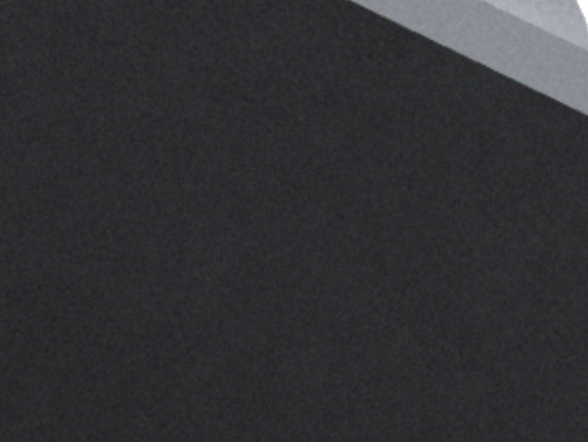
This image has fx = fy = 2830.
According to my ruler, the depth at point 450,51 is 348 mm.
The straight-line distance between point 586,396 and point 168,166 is 64 mm.
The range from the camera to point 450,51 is 348 mm.
